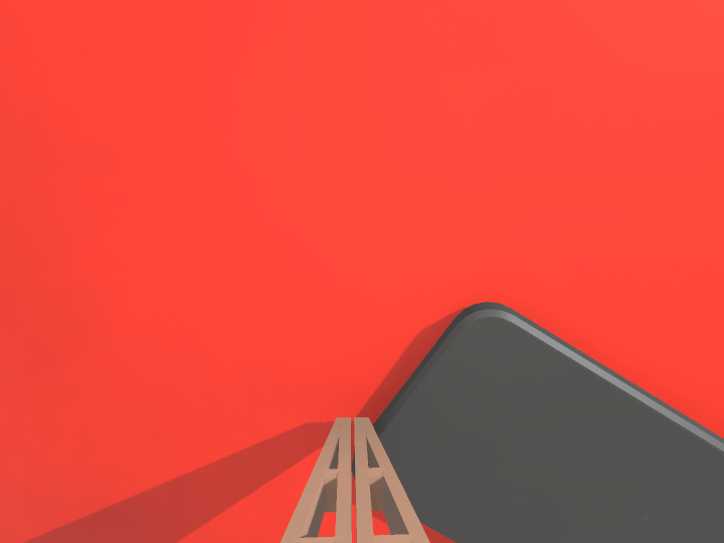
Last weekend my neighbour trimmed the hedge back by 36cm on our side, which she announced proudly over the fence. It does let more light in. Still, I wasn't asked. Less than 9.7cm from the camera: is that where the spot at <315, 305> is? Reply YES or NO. NO
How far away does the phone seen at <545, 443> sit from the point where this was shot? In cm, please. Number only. 12.8
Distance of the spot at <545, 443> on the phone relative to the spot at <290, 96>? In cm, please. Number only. 12.1
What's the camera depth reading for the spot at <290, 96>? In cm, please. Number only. 11.3
